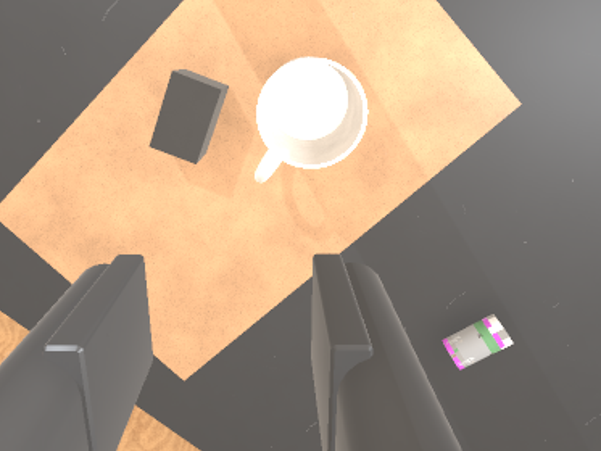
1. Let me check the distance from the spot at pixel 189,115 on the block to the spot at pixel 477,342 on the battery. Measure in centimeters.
36.9 centimeters
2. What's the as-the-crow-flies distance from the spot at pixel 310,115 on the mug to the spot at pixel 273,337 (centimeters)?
25.6 centimeters
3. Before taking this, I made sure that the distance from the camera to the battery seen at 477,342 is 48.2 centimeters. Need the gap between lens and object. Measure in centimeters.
48.2 centimeters
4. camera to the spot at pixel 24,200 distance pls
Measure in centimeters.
44.8 centimeters
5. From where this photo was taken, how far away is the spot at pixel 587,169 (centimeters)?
44.4 centimeters
